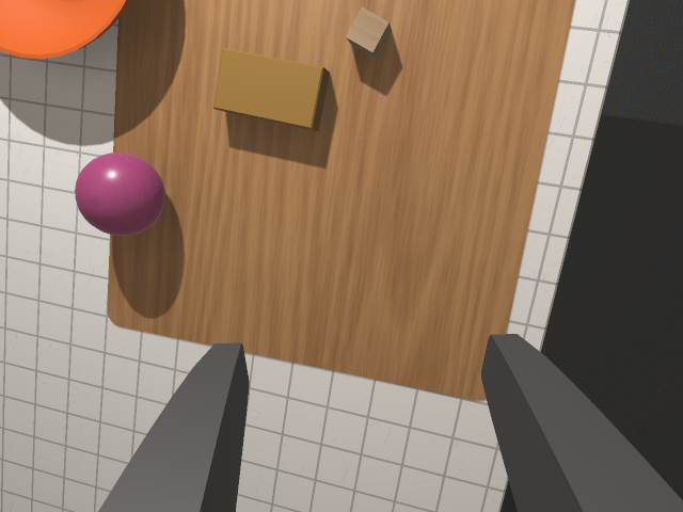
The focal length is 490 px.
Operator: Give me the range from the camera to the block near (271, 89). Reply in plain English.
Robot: Around 37.1 cm.
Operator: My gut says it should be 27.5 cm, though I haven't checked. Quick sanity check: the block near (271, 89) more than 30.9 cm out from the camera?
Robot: yep
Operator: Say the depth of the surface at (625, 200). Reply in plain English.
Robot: I'd say 113.6 cm.
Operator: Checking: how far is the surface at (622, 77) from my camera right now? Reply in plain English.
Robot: It's about 109.5 cm away.
